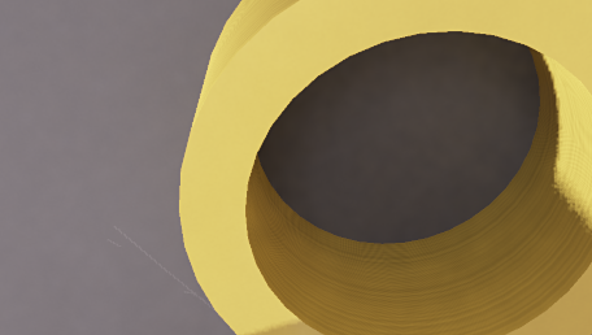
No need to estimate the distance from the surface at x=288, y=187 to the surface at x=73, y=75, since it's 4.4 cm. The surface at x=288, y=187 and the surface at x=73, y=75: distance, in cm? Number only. 4.4
